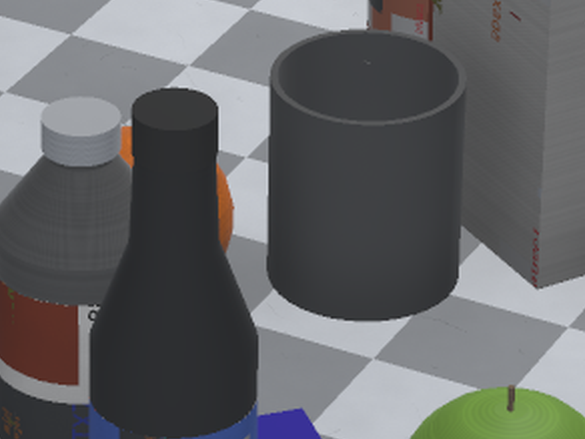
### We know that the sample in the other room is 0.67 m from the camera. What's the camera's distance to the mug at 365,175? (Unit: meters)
2.05 m

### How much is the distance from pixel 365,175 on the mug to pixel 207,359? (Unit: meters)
0.28 m

